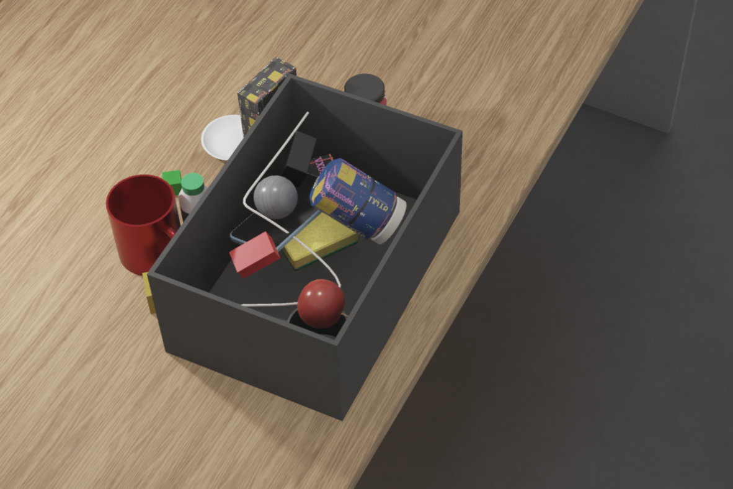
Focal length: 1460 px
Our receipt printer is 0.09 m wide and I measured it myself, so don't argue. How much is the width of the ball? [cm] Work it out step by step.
Depth ≈ 189.1 cm
Edge pixels: (253, 197), (297, 197)
Size in the image = 297 − 253 = 44 px
True size = depth × size in the image ÷ focal length = 189.1 × 44 ÷ 1460 = 5.7 cm
